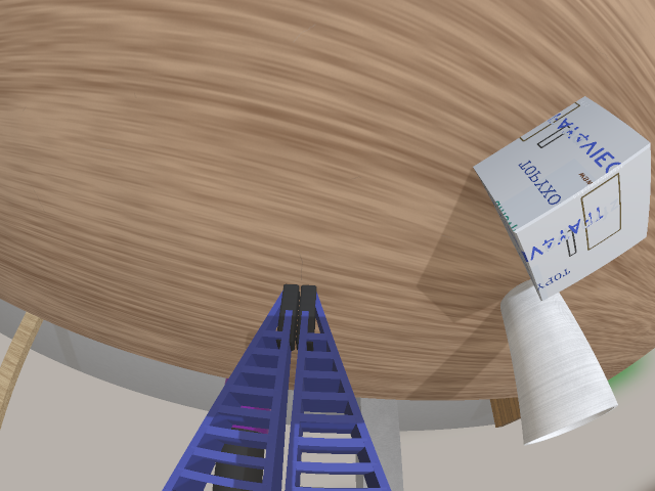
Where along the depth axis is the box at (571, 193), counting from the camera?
8.5 centimetres, roughly.
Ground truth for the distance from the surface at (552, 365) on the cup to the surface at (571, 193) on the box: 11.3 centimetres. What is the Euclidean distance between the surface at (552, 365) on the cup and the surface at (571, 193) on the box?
The stated value is 11.3 centimetres.
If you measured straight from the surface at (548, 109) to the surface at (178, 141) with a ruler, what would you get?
16.5 centimetres
